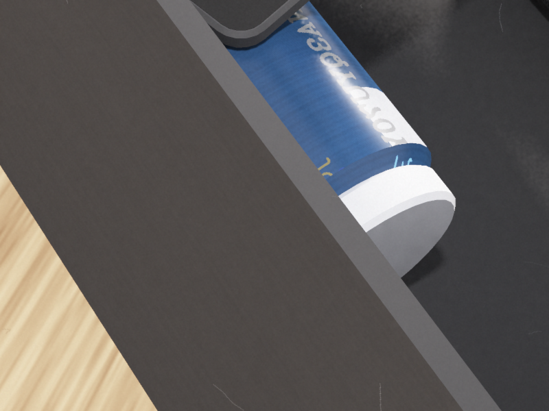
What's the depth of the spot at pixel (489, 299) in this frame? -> 49.6 cm
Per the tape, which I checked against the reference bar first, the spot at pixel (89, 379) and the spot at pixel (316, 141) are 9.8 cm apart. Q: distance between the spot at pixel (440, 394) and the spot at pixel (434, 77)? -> 26.1 cm
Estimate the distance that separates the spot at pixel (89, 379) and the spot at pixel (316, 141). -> 9.8 cm
